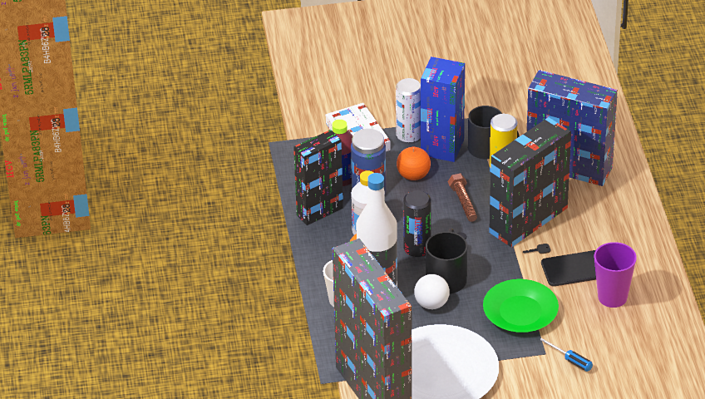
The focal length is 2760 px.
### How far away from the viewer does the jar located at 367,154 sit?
roughly 17.7 feet

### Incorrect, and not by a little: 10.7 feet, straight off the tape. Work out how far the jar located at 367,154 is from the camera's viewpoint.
10.7 feet

